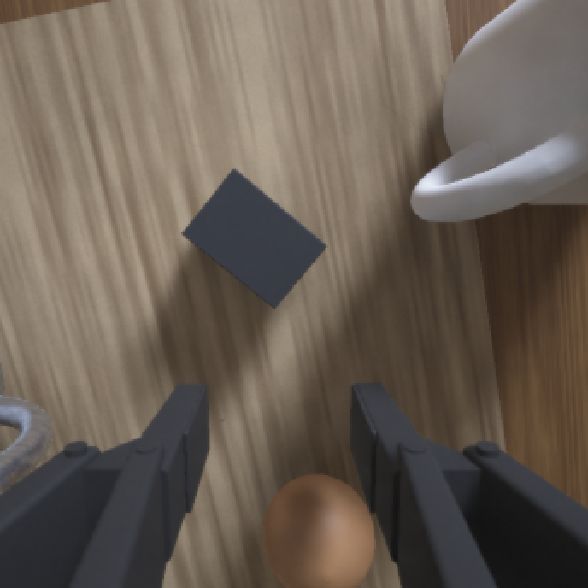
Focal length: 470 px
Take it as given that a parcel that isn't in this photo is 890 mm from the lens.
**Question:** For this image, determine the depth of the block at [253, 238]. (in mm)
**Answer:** 148 mm

